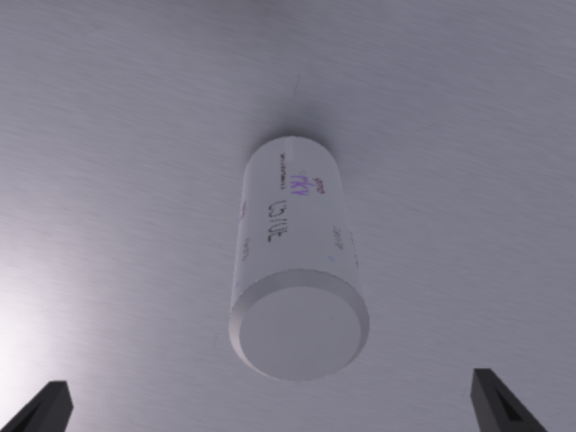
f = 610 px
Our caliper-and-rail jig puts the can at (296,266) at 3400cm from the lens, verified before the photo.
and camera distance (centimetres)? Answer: It looks closer to 22.1cm, so I'd double-check that 3400cm.
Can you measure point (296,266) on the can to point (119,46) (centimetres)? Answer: approximately 16cm
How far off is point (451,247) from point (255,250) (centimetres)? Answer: approximately 17.1cm
